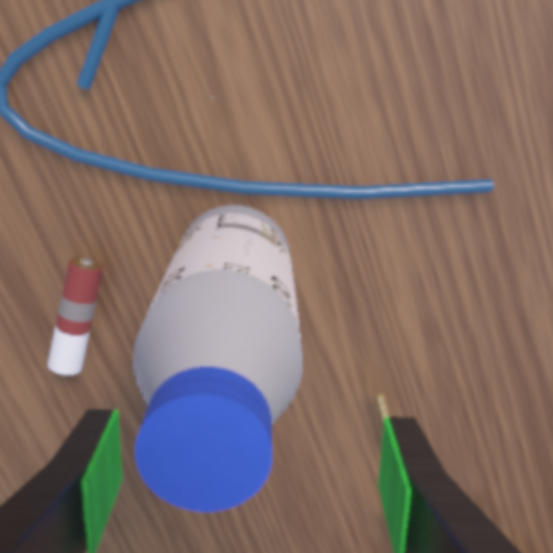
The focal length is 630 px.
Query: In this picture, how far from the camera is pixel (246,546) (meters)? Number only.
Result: 0.319
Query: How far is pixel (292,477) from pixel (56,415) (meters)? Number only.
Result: 0.116
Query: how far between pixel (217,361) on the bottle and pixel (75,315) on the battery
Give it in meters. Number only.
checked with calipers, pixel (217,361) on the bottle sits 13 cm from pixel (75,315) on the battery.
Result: 0.13
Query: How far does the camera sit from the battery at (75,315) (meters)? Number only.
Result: 0.257
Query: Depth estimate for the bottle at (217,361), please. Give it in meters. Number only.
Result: 0.147
